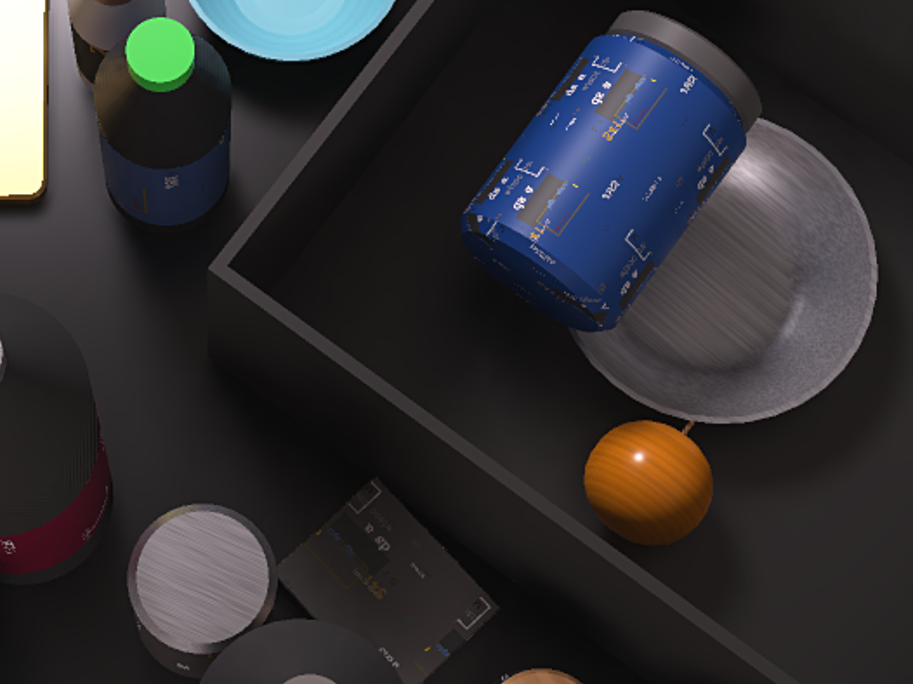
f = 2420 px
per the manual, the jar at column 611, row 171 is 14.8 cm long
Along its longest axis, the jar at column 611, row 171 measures 14.8 cm.
